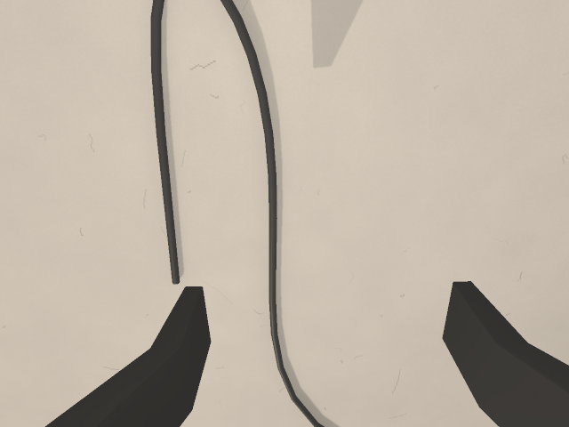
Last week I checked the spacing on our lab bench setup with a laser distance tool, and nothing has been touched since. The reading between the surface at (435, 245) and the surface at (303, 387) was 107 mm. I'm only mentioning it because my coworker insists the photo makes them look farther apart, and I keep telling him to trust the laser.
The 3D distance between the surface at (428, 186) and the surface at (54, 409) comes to 231 mm.
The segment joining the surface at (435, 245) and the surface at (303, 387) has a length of 107 mm.
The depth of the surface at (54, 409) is 203 mm.
